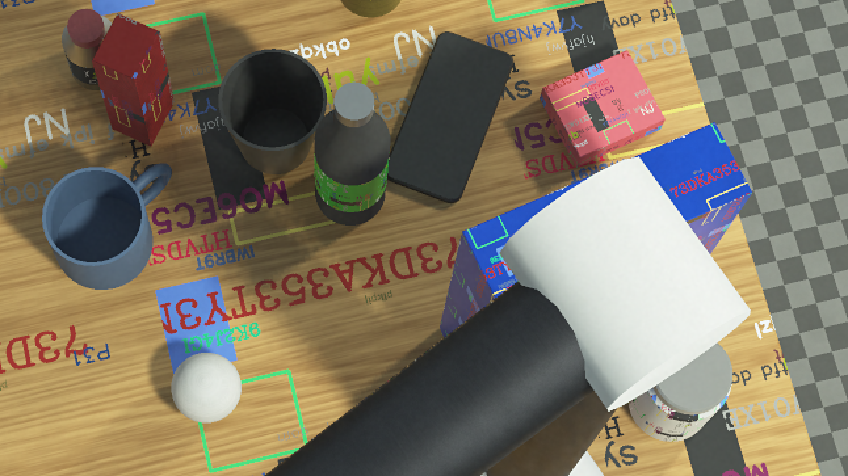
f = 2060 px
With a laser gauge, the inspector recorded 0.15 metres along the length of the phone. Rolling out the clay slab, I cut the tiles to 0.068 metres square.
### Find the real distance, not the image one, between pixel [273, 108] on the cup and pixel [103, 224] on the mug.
0.18 metres.

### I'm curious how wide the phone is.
0.07 metres.

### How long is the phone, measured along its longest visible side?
0.15 metres.

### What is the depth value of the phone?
1.82 metres.

